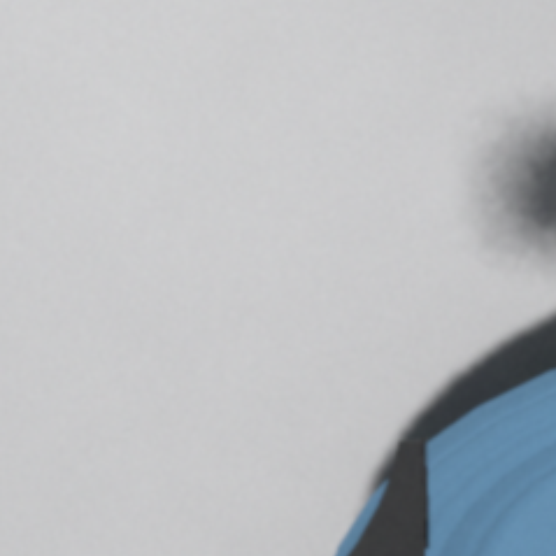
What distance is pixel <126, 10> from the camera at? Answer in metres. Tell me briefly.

Close to 0.175m.

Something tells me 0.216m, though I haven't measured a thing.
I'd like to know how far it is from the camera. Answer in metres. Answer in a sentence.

It's 0.175m away.

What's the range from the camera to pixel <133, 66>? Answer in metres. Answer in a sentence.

It's about 0.182m away.

